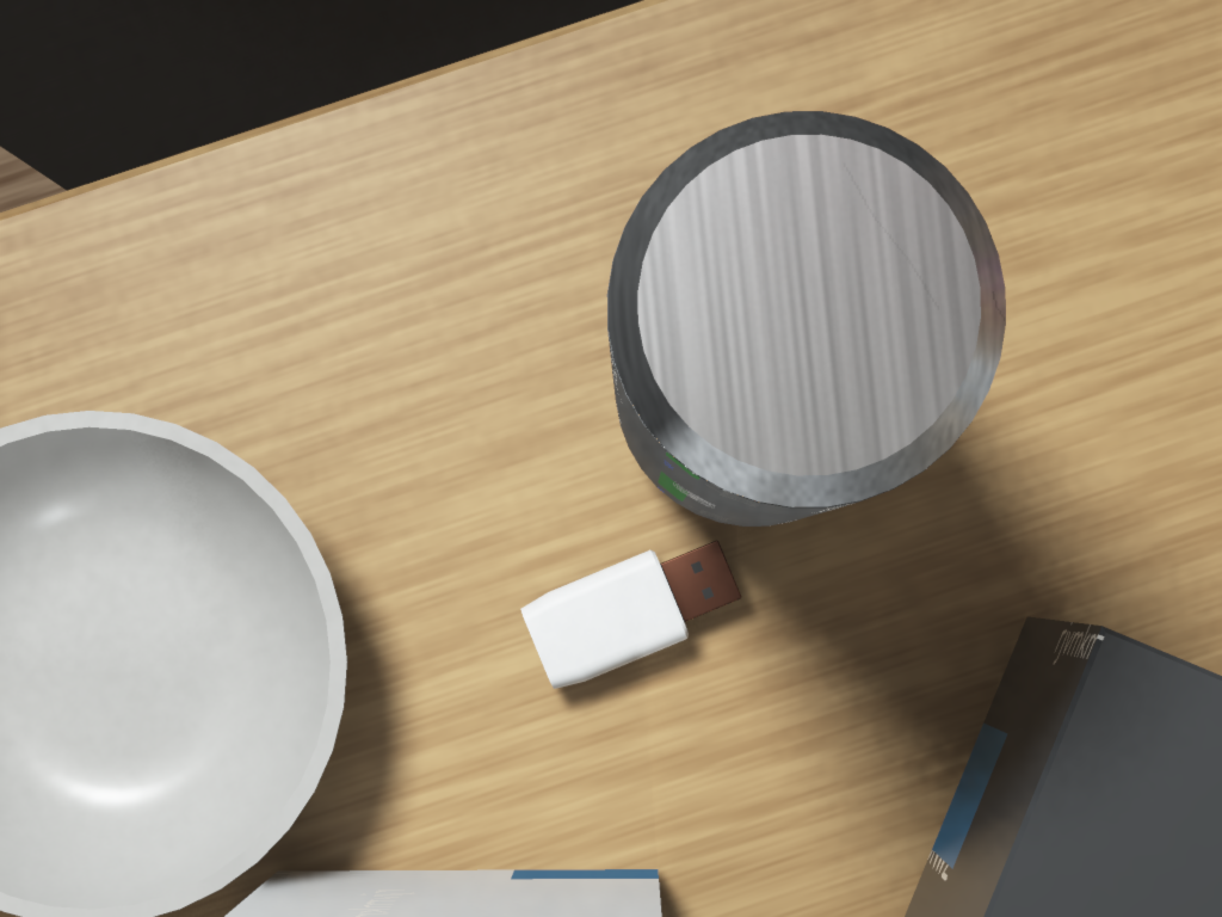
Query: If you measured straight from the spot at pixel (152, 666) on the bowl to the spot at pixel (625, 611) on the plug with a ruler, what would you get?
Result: 3.6 in
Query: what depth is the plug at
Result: 15.7 in
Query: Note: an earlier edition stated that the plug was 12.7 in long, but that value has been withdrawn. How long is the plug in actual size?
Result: 1.5 in
